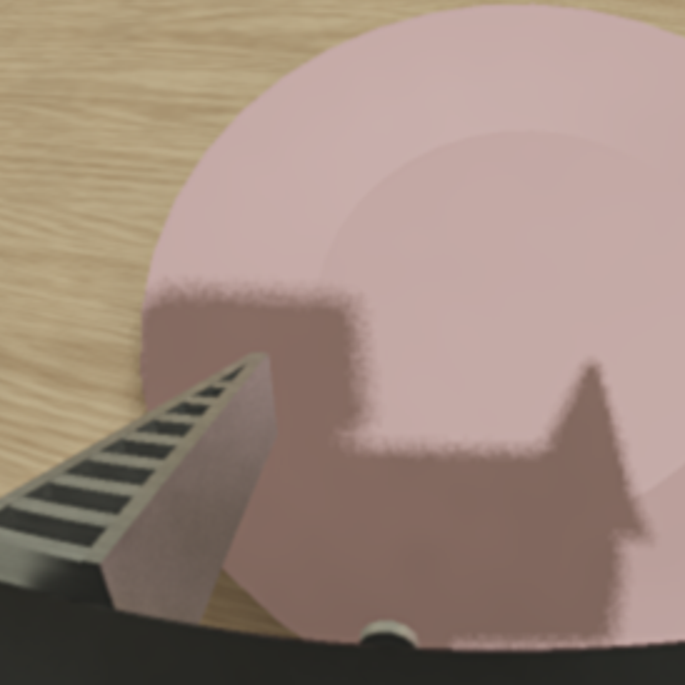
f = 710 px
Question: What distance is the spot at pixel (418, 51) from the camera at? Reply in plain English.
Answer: The camera is separated from the spot at pixel (418, 51) by 9.8 inches.

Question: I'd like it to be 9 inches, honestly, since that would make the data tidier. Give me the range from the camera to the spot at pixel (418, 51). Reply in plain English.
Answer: Along the camera's viewing axis, the spot at pixel (418, 51) is 9.8 inches out.

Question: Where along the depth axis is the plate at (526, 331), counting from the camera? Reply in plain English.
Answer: The z-distance from the camera to the plate at (526, 331) is 8.3 inches.

